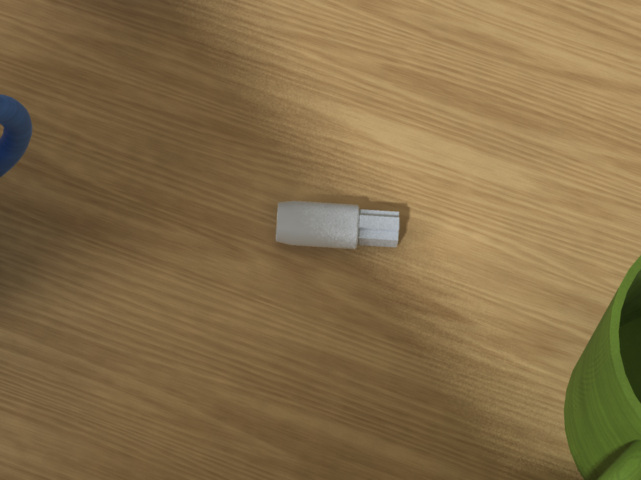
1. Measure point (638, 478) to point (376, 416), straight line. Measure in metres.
about 0.112 meters
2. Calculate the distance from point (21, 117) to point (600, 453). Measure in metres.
about 0.229 meters
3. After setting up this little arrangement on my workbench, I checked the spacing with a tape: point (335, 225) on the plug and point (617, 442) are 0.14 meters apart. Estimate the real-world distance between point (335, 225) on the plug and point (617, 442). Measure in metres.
0.14 meters
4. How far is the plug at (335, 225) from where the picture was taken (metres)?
about 0.717 meters
